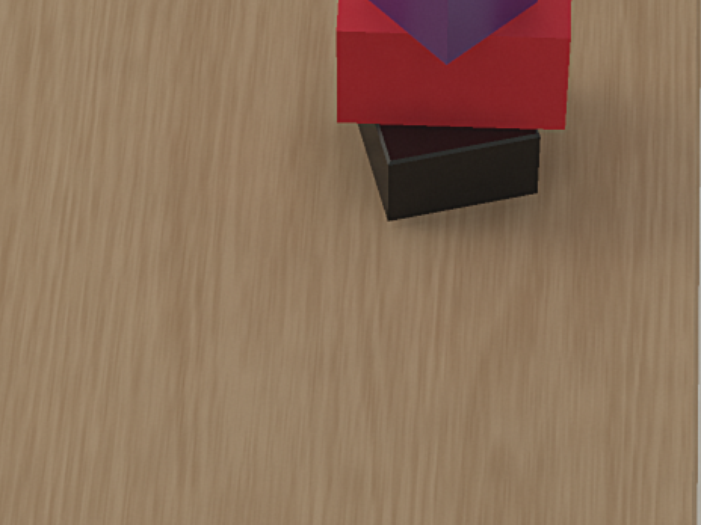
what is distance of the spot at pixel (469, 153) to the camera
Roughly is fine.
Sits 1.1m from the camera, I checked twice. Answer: 1.1m.
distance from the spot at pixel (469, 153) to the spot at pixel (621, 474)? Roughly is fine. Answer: 0.1m.
